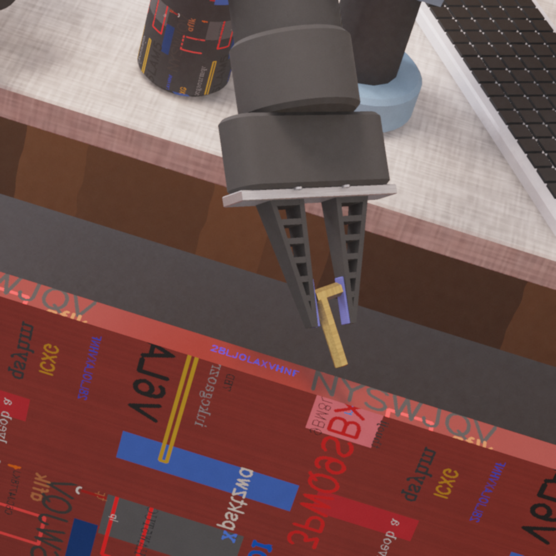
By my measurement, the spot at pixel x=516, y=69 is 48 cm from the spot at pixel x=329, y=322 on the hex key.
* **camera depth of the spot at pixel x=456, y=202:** 112 cm
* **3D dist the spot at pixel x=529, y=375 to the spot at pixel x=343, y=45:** 106 cm
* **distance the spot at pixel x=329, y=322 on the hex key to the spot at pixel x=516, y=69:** 48 cm
